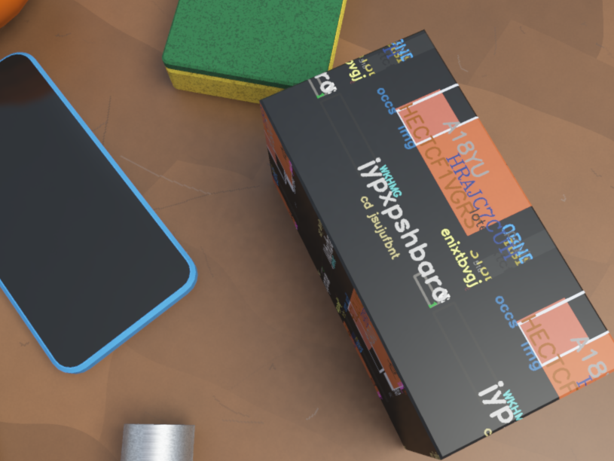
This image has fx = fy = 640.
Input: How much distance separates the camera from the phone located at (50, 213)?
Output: 27.6 cm
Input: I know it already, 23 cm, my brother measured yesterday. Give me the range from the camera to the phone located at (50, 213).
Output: 23 cm
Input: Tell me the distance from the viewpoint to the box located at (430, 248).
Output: 16.6 cm
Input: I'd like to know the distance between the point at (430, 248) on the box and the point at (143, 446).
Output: 10.4 cm
